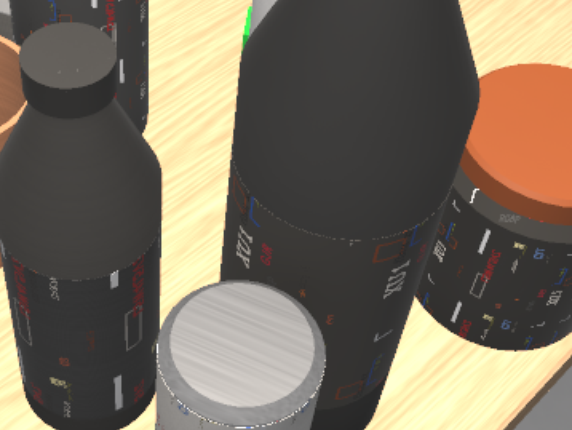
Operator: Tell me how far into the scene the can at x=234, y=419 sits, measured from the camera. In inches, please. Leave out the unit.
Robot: 12.6
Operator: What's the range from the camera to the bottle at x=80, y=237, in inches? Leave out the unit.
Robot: 13.8
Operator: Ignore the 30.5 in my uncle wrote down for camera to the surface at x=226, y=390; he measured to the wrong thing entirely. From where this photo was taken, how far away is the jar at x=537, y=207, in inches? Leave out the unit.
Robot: 16.8
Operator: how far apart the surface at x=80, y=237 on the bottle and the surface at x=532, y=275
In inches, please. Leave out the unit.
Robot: 7.8
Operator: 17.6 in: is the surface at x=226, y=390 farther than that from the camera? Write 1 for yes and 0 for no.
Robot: 0
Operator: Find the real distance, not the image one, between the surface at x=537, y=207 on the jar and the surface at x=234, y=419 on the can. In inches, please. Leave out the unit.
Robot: 6.6
